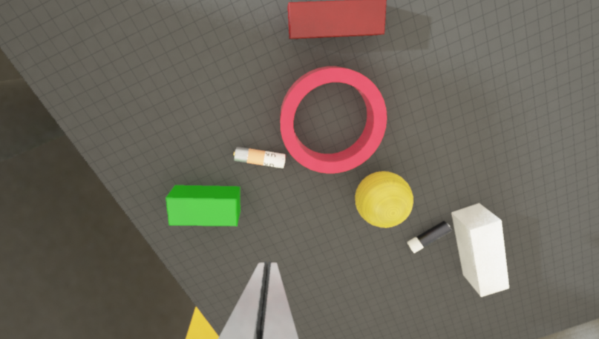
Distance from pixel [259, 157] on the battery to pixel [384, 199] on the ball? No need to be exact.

Estimated: 13 cm.

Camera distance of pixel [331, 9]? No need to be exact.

The camera is 24 cm from pixel [331, 9].

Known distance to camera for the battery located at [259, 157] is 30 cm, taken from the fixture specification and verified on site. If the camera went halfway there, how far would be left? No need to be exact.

That comes to 15 cm.

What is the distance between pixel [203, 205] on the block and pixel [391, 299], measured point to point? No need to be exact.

I get 27 cm.

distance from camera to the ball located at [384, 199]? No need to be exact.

28 cm from the camera.

